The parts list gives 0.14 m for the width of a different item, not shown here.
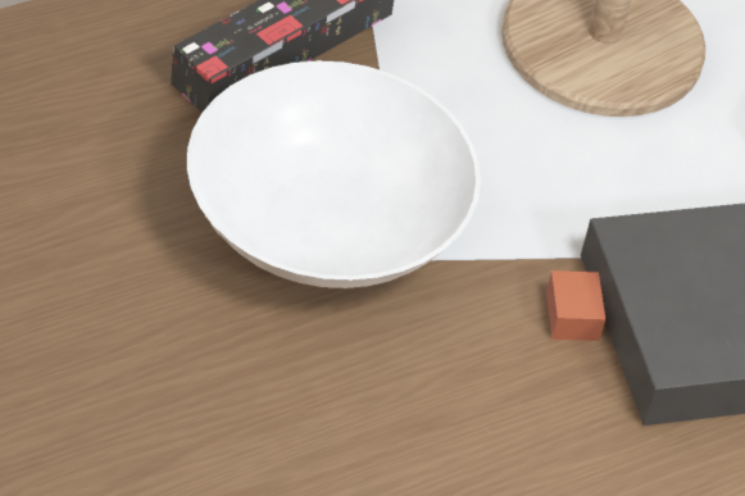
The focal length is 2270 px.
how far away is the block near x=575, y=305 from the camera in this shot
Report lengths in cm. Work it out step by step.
Actual size: about 3.5 cm
Edge pixels: (548, 305), (603, 305)
Size in pixels = 603 - 548 = 55 px
Distance = focal length * actual size / size in pixels = 2270 * 3.5 / 55 = 144.5 cm
